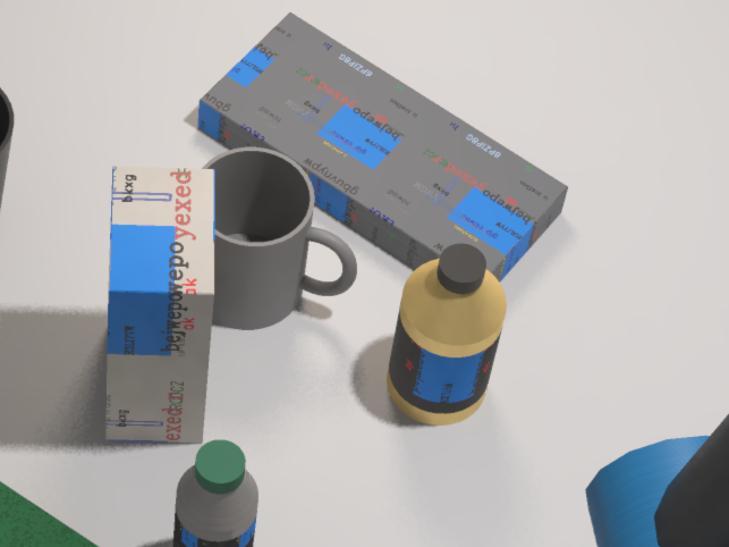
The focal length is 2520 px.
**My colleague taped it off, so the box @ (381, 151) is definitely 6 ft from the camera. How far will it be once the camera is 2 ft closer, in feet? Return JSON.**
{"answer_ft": 4}

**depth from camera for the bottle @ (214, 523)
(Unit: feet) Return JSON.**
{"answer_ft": 5}

